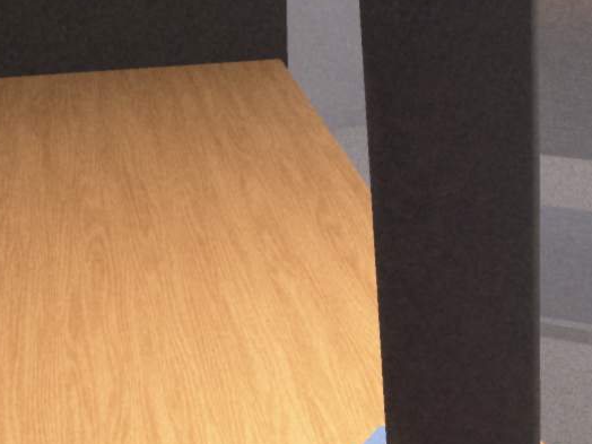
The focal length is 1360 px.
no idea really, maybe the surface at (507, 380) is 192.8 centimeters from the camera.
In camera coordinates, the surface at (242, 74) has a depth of 196.7 centimeters.
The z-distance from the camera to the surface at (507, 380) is 63.5 centimeters.
